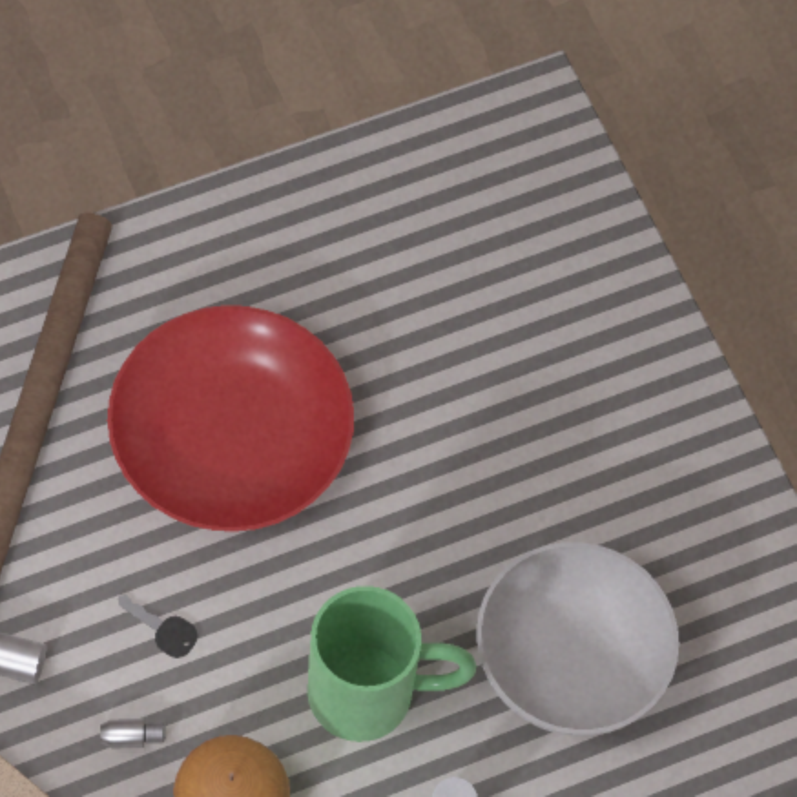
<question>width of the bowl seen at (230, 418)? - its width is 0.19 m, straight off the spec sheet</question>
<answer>0.19 m</answer>
